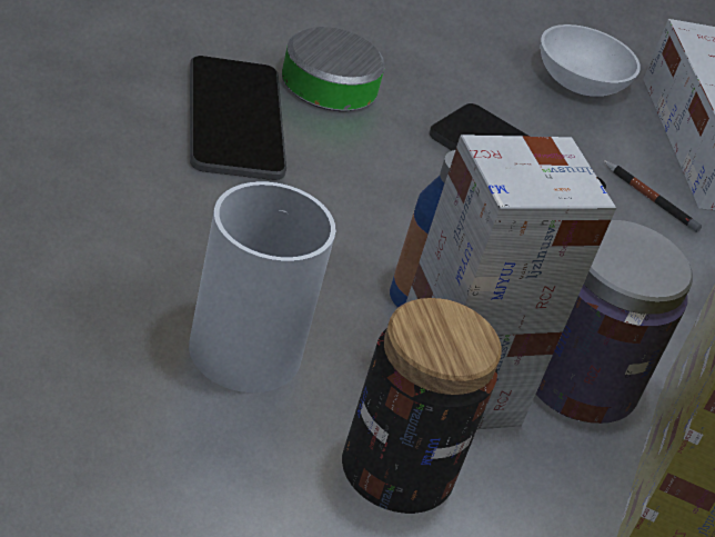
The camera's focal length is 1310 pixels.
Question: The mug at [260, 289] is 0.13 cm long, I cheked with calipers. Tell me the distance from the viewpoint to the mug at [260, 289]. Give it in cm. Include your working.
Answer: 0.13 cm can't be right, so I'll go by the picture.
Actual span ≈ 13.5 cm
Edges: (232, 389), (283, 184)
Span in pixels = sqrt((283 - 232)^2 + (389 - 184)^2) = 211 px
Depth = focal length * actual span / span in pixels = 1310 * 13.5 / 211 = 83.8 cm
